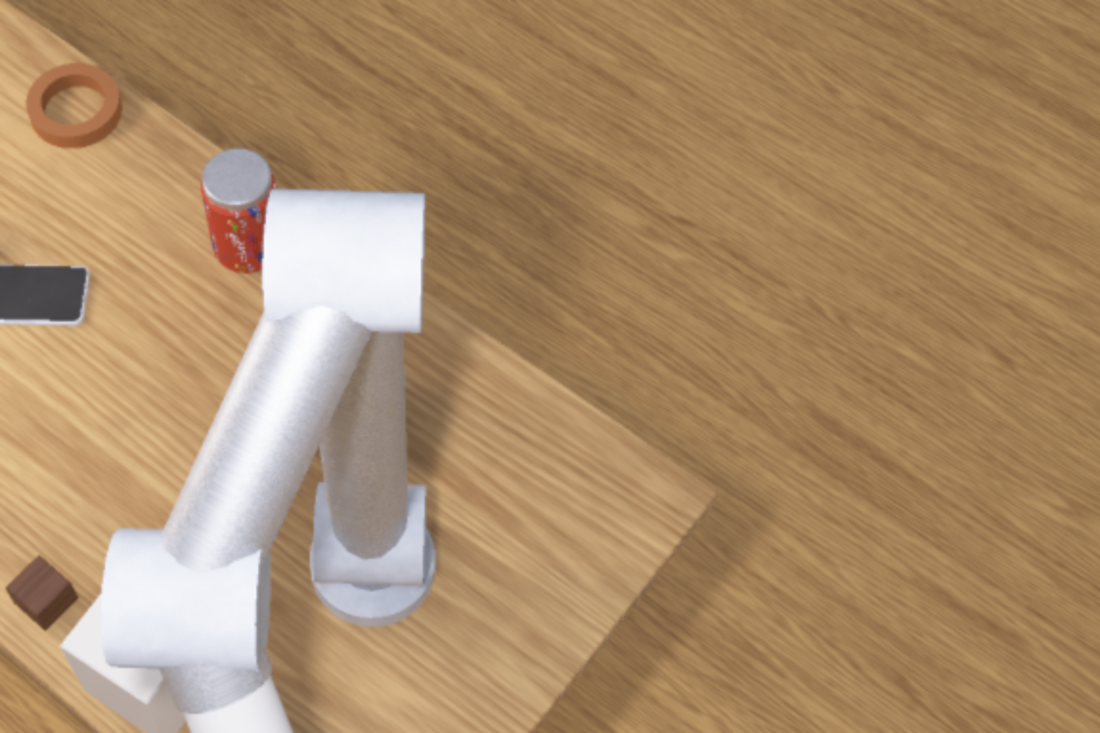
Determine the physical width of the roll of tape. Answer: I'd say 0.11 meters.
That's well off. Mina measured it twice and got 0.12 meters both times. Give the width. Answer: According to the information above, 0.12 meters.
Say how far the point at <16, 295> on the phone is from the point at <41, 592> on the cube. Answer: I get 0.41 meters.
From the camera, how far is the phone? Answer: 2.04 meters.
